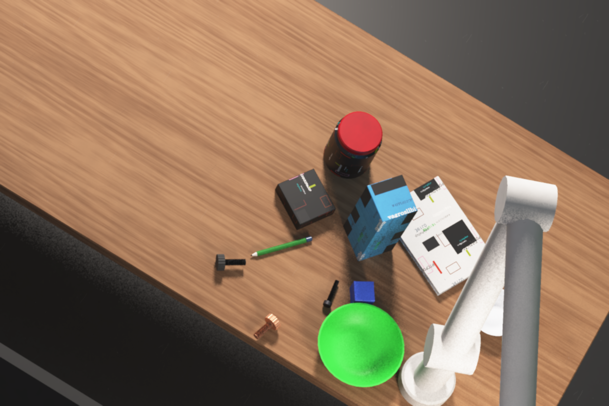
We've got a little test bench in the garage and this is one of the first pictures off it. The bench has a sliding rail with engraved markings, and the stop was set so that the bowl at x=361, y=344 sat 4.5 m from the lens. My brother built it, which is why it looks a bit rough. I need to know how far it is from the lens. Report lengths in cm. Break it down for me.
Depth ≈ 450.0 cm (as stated)
There's nothing to calculate: the depth is 450.0 cm.
